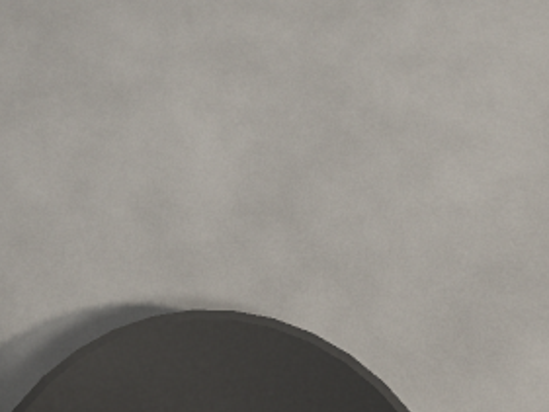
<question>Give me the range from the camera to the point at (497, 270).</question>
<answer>About 0.284 metres.</answer>
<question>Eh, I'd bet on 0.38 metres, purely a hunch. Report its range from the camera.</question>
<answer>About 0.284 metres.</answer>
